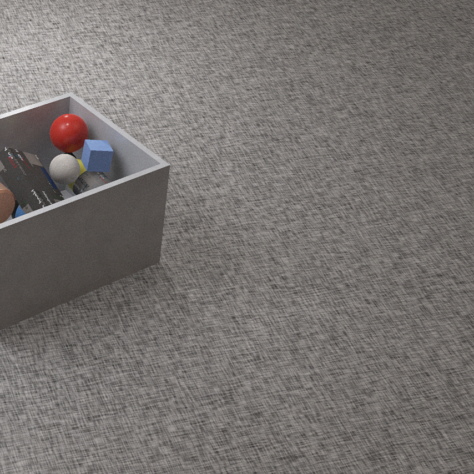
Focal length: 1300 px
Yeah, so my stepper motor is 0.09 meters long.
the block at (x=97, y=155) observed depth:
2.39 meters
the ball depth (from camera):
2.37 meters
